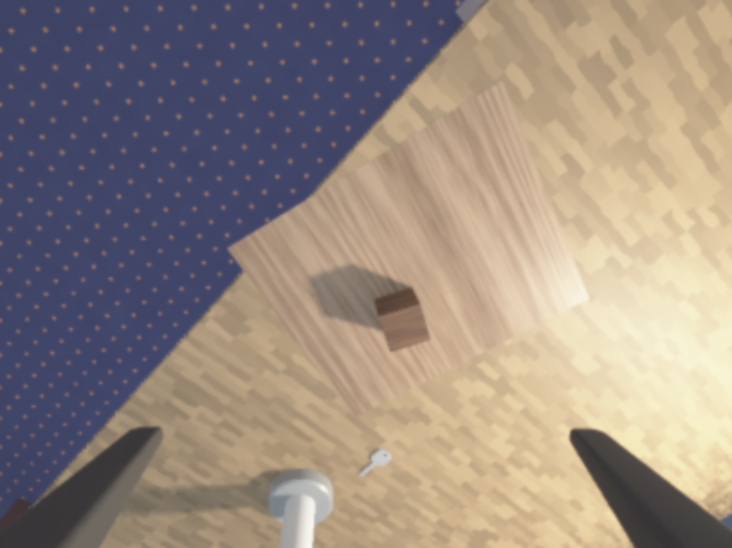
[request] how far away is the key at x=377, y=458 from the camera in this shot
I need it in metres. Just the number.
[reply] 0.52
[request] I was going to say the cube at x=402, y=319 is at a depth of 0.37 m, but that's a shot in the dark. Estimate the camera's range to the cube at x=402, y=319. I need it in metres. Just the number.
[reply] 0.4
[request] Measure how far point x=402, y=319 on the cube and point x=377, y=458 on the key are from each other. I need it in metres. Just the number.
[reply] 0.24
